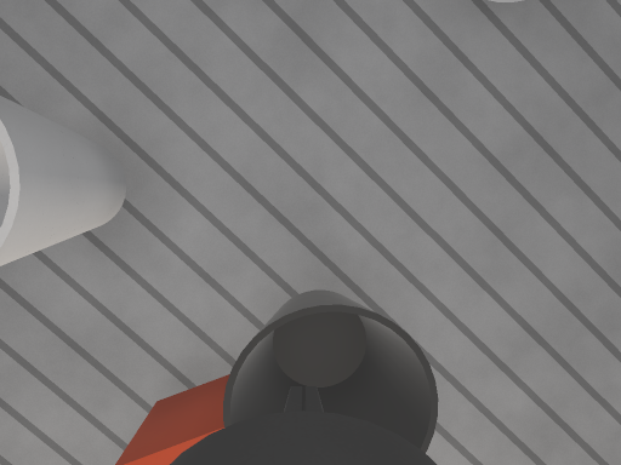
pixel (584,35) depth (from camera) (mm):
239
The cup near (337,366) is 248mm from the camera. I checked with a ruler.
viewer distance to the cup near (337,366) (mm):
248
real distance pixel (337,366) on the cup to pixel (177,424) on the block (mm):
95
